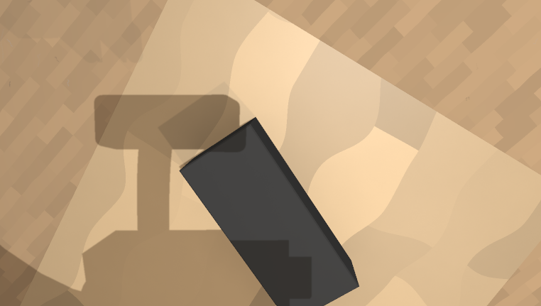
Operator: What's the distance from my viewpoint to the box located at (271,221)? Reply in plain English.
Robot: The range from the camera to the box located at (271,221) is 23.9 cm.
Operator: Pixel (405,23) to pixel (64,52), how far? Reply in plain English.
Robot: The vector from pixel (405,23) to pixel (64,52) has a length of 22.2 cm.
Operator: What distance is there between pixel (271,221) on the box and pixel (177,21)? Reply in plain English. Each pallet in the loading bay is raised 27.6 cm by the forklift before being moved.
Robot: The Euclidean distance from pixel (271,221) on the box to pixel (177,21) measures 14.1 cm.
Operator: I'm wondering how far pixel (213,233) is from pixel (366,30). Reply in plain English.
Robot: Pixel (366,30) and pixel (213,233) are 17.2 cm apart.
